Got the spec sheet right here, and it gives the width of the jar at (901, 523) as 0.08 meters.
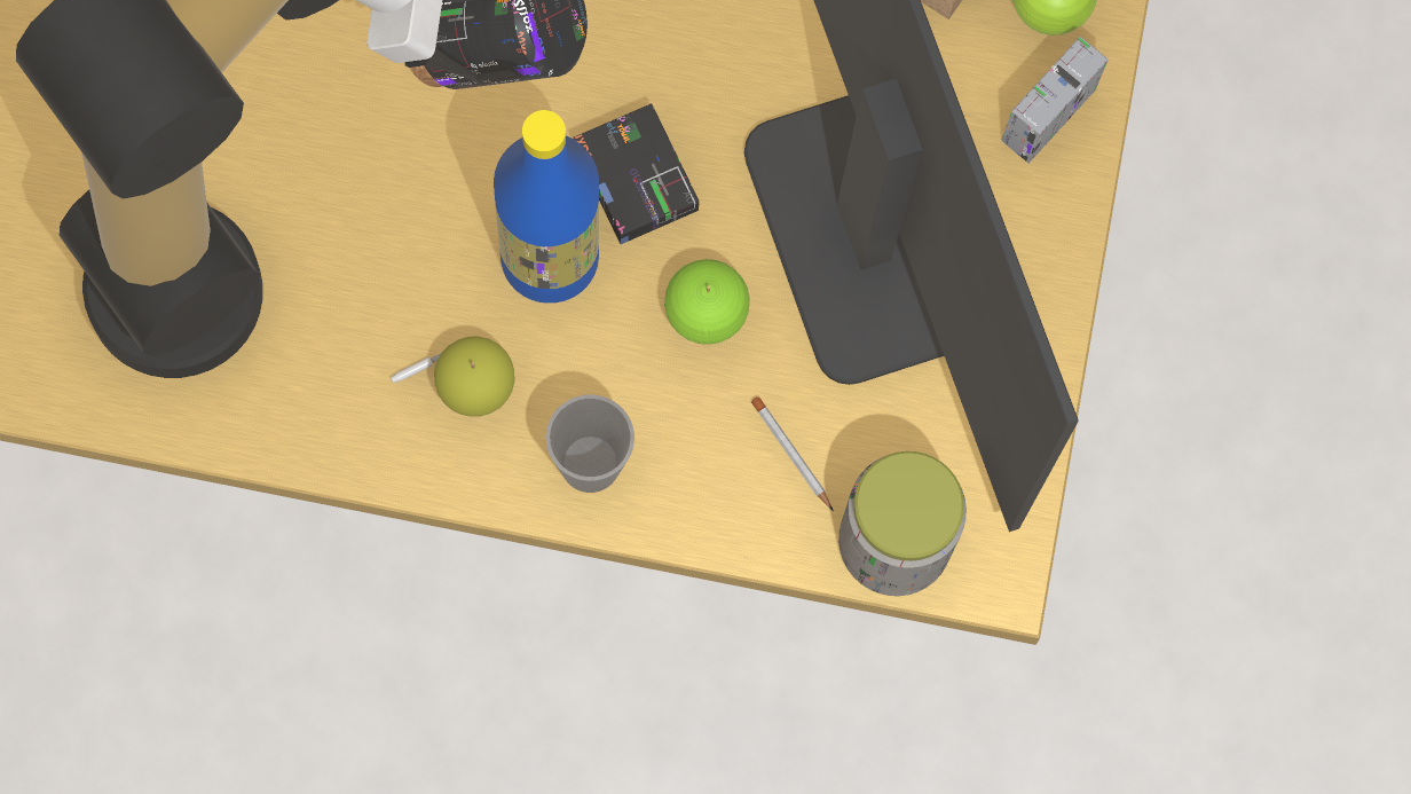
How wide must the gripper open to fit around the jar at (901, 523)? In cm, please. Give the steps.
Real size ≈ 8.0 cm (your figure)
Answer: 8.0 cm
